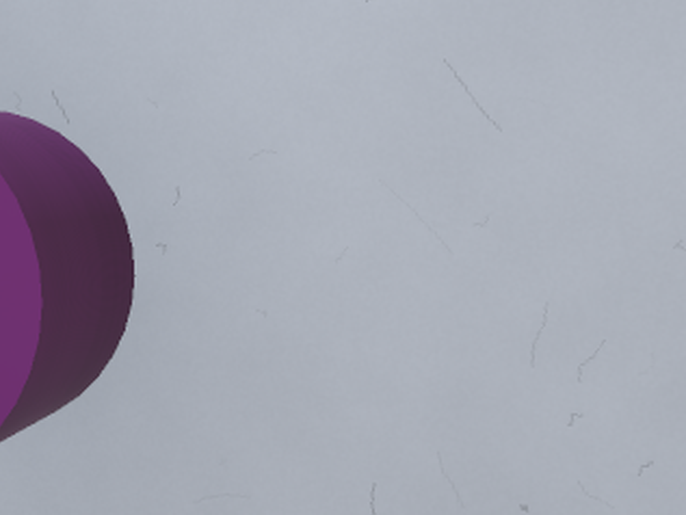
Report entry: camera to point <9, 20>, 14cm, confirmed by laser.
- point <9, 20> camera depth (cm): 14
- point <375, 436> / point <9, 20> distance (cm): 6.8
